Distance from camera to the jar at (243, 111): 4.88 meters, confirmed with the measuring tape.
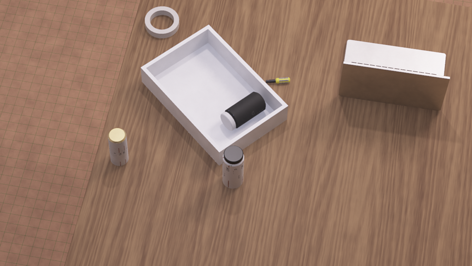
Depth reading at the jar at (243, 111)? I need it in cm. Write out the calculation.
Distance = 488.0 cm (from the question)
There's nothing to calculate: the depth is 488.0 cm.
